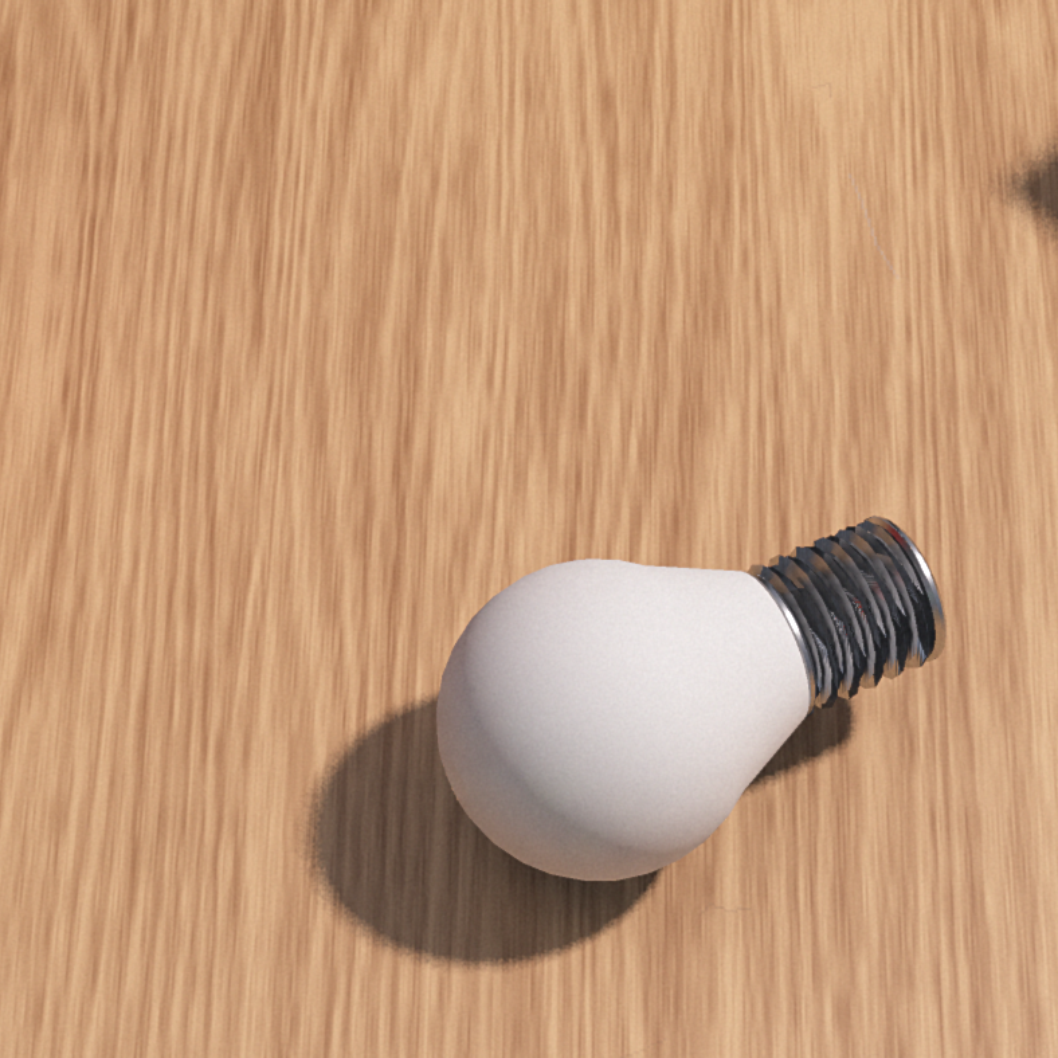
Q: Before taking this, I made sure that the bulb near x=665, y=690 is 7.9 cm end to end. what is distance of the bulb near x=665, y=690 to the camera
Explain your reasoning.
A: Physical span ≈ 7.9 cm (given)
Edge pixels: (471, 819), (839, 529)
Apparent span = √((839 - 471)² + (819 - 529)²) = 469 px
Focal length ≈ 3980 px
Depth = focal length × physical span / apparent span = 3980 × 7.9 / 469 = 67.0 cm
